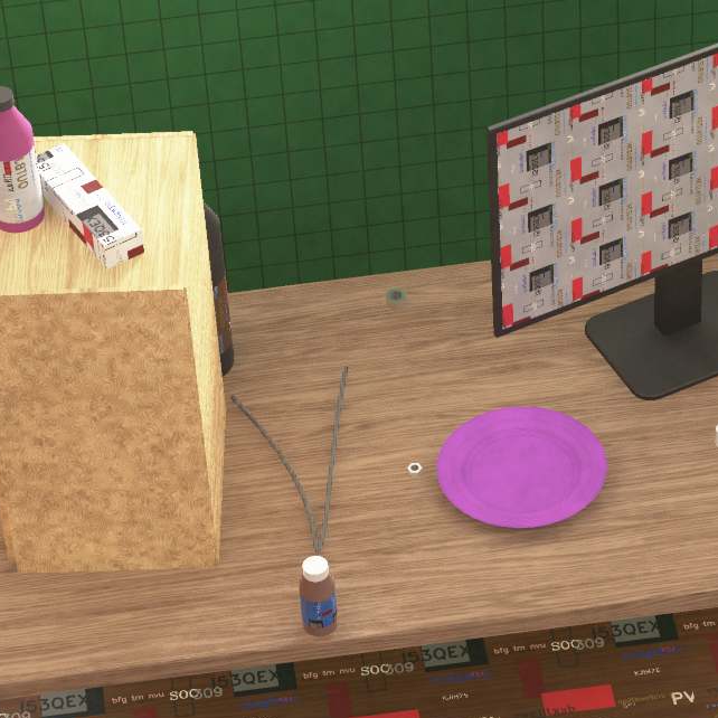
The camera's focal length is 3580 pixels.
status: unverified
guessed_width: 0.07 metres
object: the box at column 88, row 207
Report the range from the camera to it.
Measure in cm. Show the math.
Actual span ≈ 5.9 cm
Opposite edges: (67, 224), (105, 190)
Apparent span = √((105 − 67)² + (224 − 190)²) = 51 px
Depth = focal length × actual span / apparent span = 3580 × 5.9 / 51 = 414.2 cm
